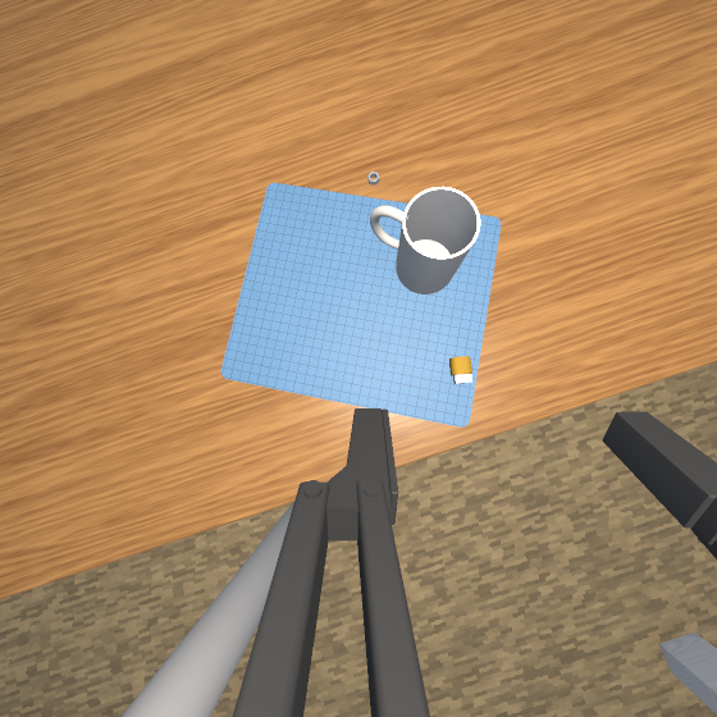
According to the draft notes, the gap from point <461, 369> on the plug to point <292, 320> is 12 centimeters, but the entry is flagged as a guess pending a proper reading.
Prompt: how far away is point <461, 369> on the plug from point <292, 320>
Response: around 20.1 centimeters

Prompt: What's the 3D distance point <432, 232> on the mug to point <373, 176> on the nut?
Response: around 11.1 centimeters

